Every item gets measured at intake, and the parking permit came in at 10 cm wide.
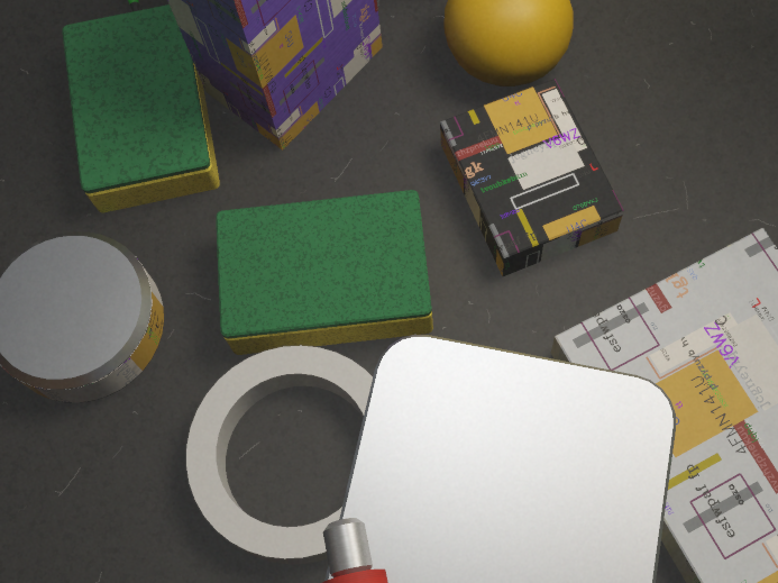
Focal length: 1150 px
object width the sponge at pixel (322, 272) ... 7.5 cm
